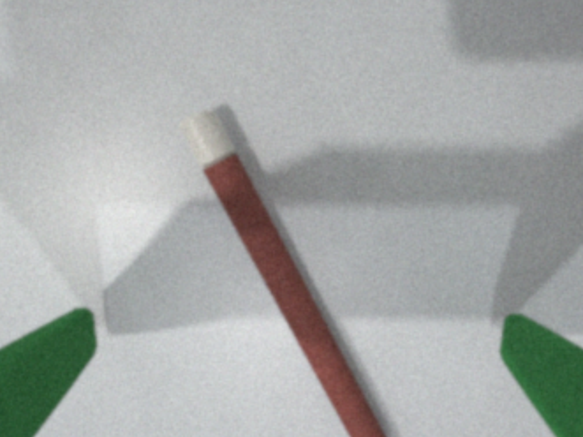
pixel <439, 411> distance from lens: 11.9 cm
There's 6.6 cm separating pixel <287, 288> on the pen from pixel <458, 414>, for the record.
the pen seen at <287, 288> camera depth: 9.6 cm
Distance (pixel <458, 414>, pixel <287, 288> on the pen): 6.6 cm
